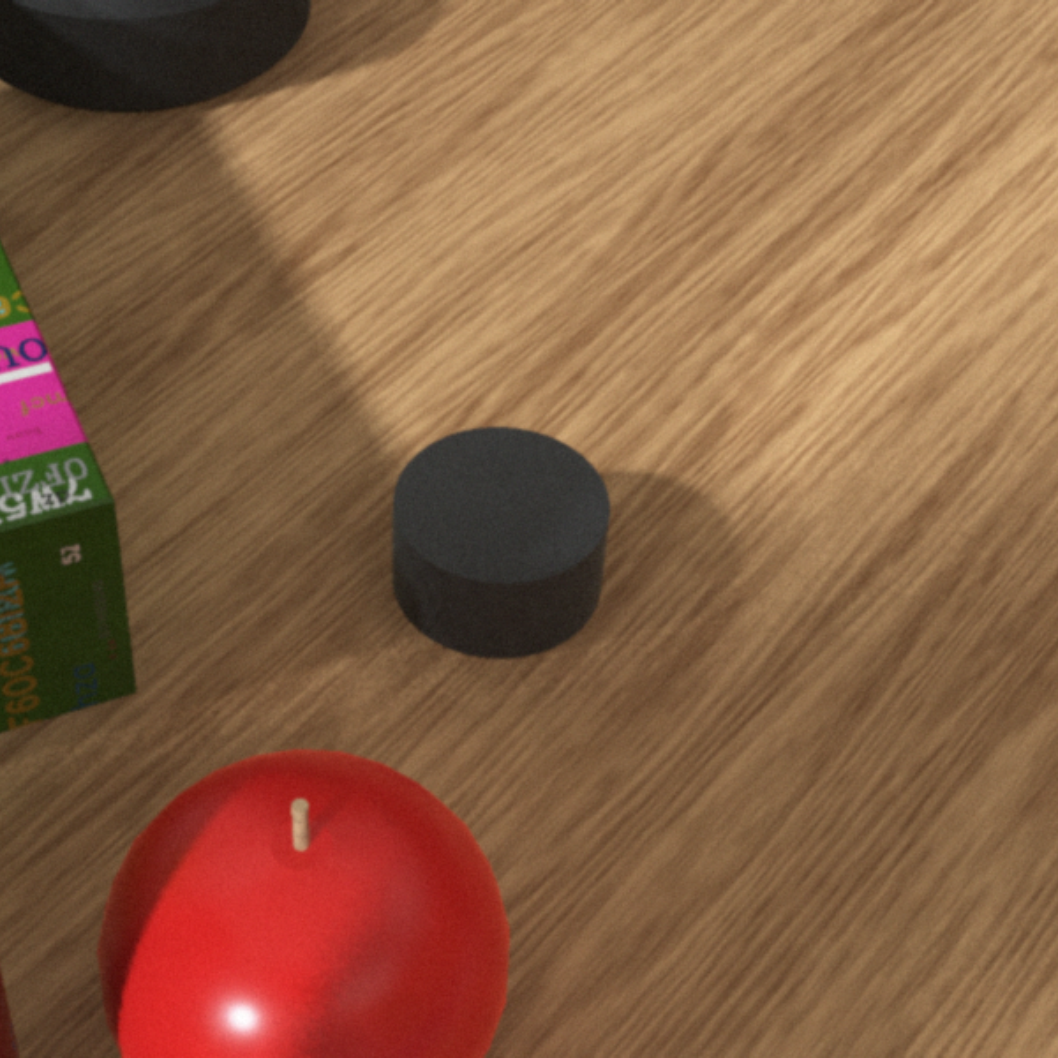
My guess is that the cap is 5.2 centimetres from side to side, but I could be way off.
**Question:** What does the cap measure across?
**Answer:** 4.2 centimetres.

